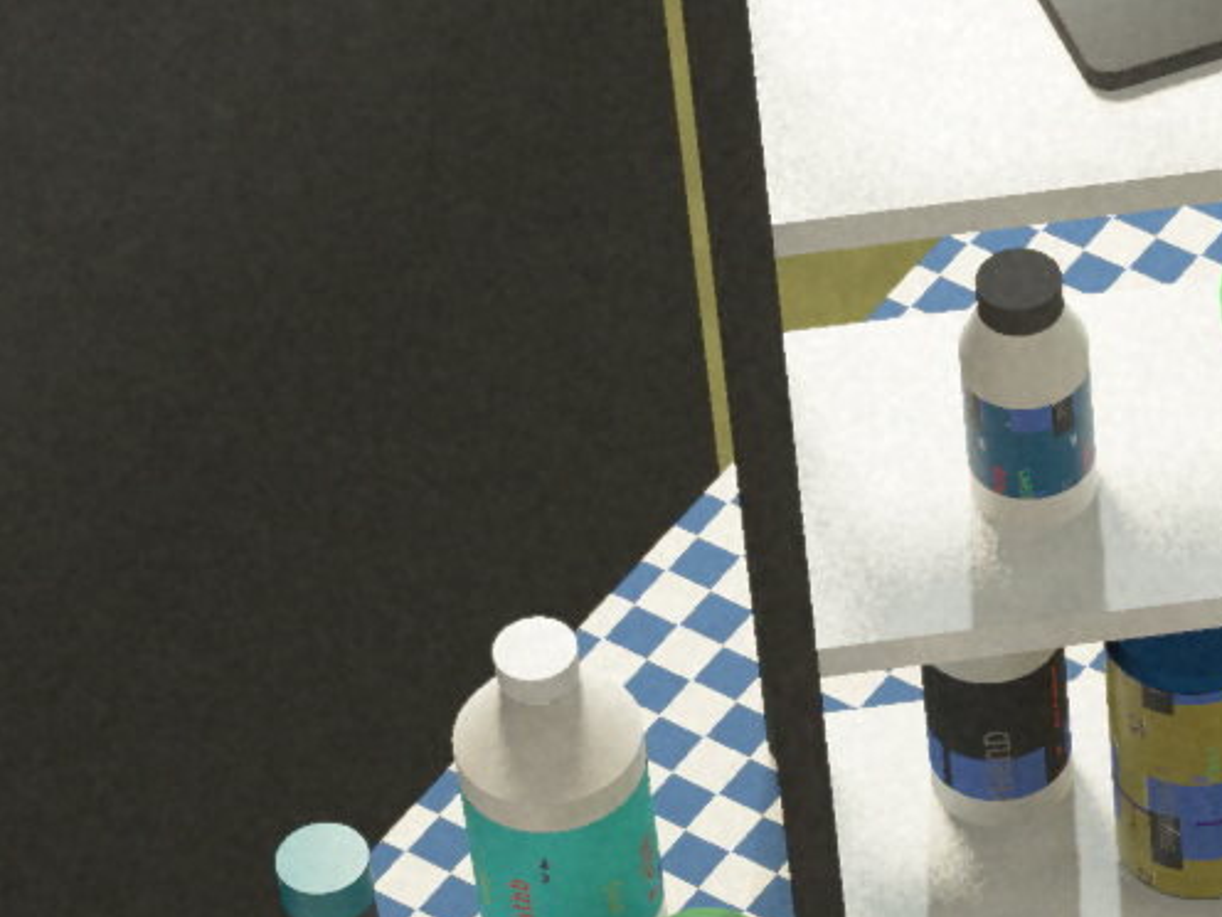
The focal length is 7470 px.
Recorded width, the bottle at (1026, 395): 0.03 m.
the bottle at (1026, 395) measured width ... 0.03 m.
